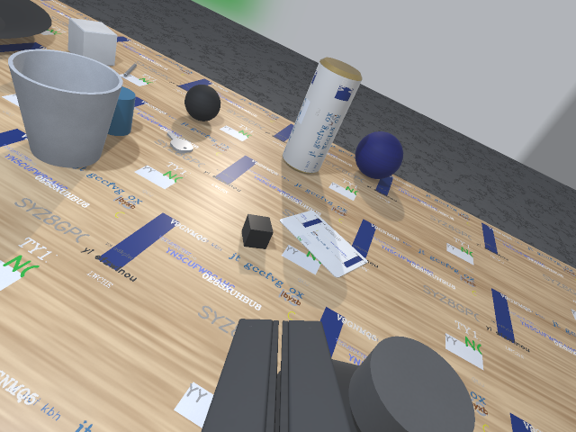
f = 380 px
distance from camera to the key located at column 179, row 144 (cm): 42.9
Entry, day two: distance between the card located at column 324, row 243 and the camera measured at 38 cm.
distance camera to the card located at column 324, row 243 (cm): 38
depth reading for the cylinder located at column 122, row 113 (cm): 38.7
